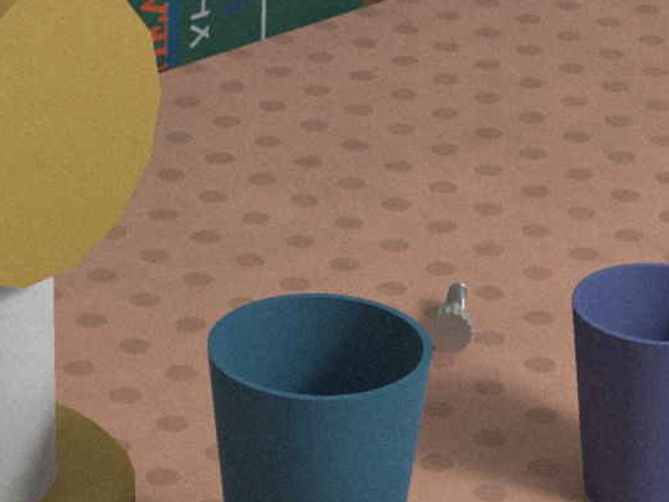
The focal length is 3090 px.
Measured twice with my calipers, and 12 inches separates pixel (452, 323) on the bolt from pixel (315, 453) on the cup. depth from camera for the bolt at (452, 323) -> around 60 inches
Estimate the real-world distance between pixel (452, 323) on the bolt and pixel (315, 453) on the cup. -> 12 inches
